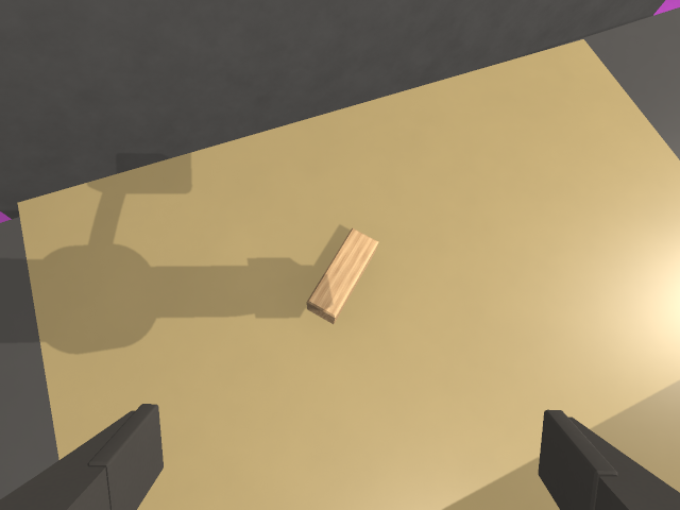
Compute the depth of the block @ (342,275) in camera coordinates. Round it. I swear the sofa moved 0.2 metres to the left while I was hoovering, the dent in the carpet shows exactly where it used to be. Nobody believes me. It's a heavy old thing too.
0.31 metres, roughly.
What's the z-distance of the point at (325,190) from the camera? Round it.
I'd estimate 0.37 metres.
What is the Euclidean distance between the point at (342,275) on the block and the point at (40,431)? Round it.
My estimate is 0.23 metres.
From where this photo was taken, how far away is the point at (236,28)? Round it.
It's roughly 0.69 metres from the lens.
